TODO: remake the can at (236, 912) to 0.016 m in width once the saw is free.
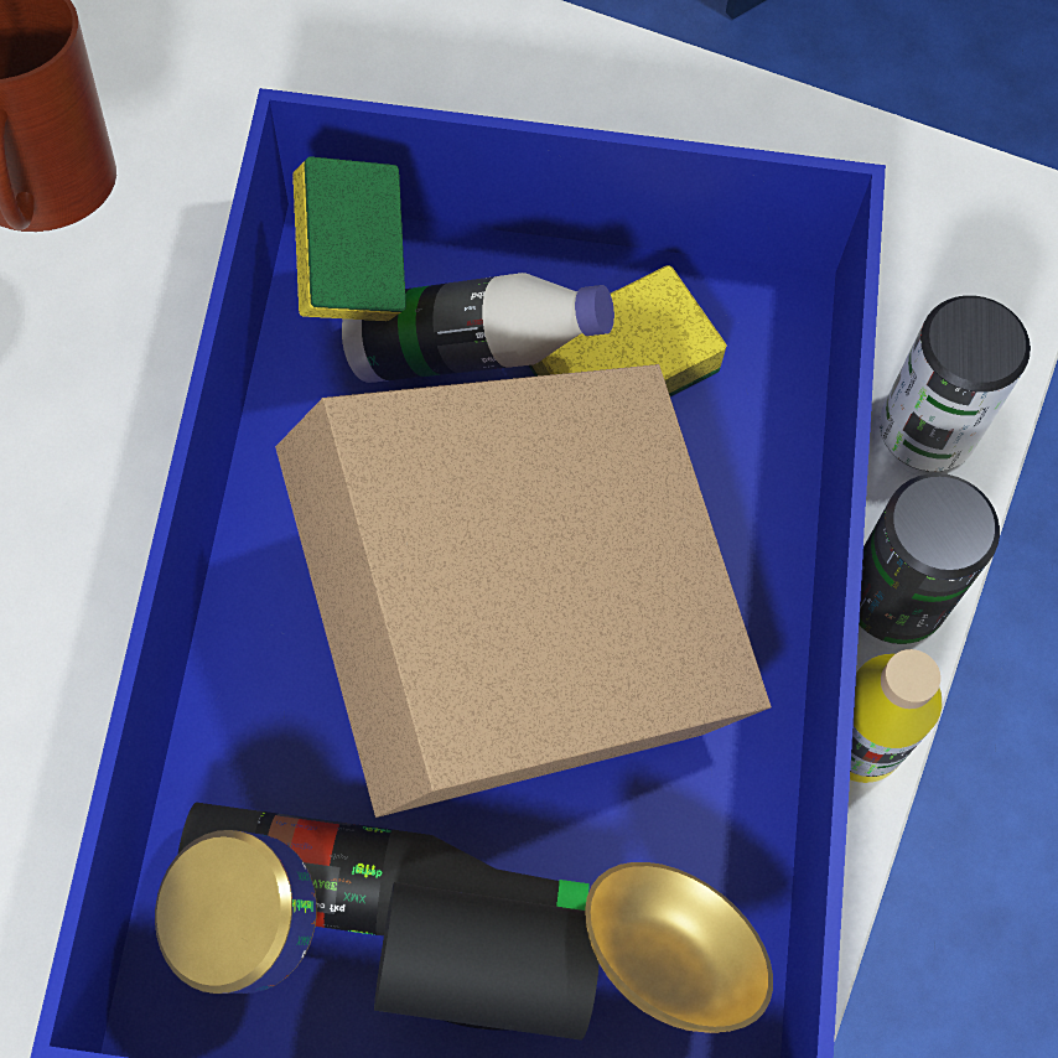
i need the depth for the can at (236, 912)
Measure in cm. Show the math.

Real size ≈ 8.9 cm
Opposite edges: (155, 911), (316, 911)
Size in the image = 316 - 155 = 161 px
Focal length ≈ 1690 px
Depth = focal length × real size / size in the image = 1690 × 8.9 / 161 = 93.4 cm
